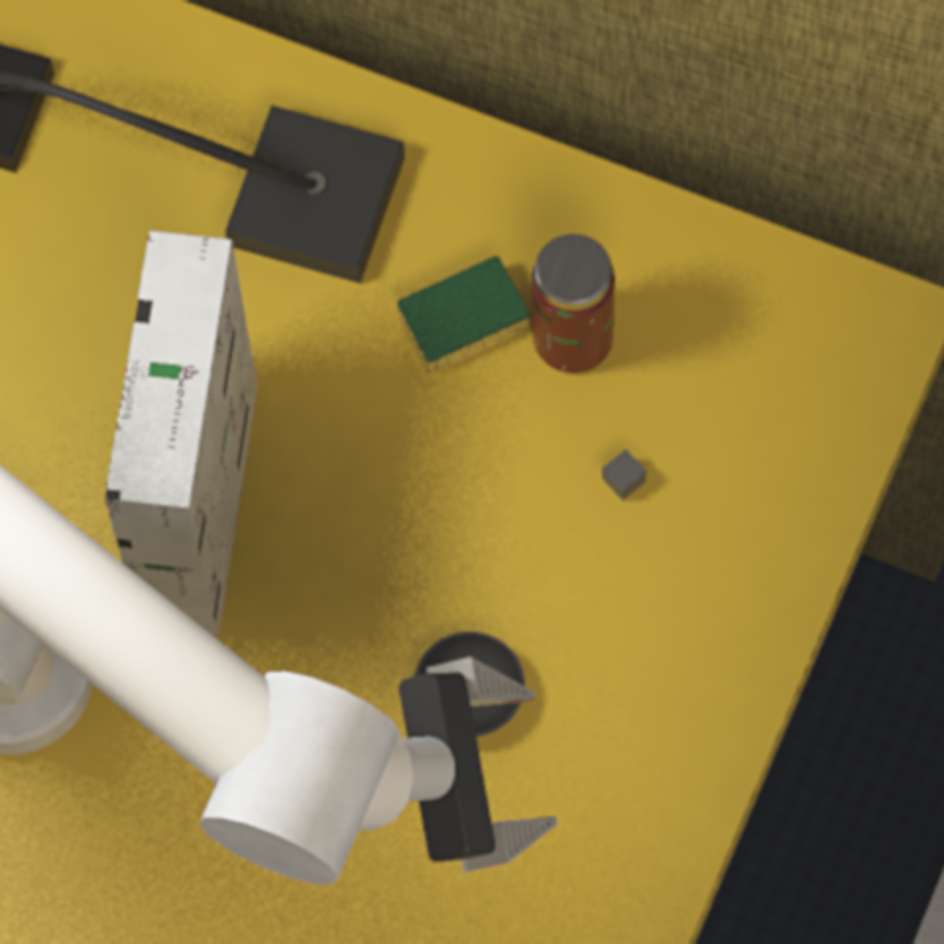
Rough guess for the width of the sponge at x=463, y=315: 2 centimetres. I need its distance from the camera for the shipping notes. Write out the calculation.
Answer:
Physical size ≈ 6.3 cm
Edge pixels: (446, 277), (480, 350)
Size in the image = √((480 − 446)² + (350 − 277)²) = 81 px
Focal length ≈ 4380 px
Distance from the camera = focal length × physical size / size in the image = 4380 × 6.3 / 81 = 340.7 cm
